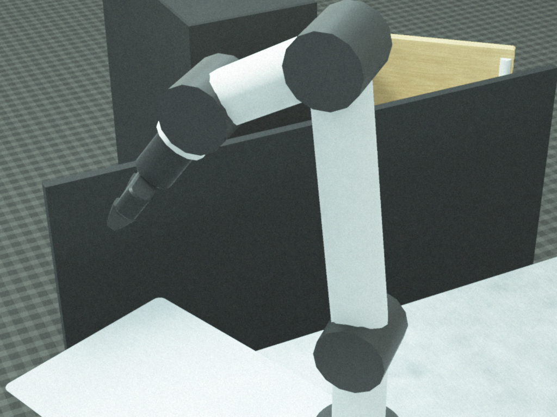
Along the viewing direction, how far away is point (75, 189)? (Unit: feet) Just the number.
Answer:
6.4
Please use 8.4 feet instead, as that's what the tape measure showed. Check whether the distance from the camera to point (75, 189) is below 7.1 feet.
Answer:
no
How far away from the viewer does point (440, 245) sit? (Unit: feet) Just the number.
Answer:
10.4
